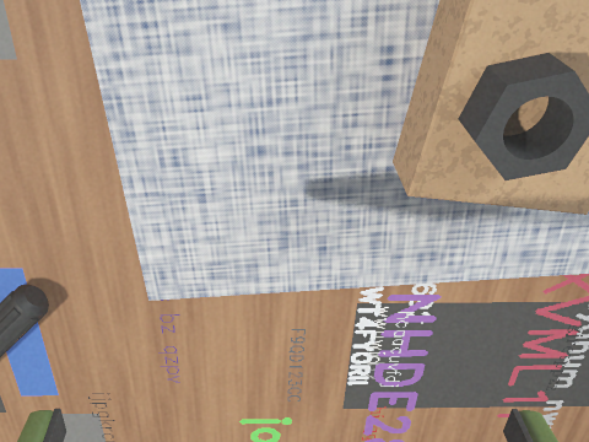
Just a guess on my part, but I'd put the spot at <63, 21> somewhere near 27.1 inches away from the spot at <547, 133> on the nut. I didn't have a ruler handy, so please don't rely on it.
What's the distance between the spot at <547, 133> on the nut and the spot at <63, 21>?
6.4 inches
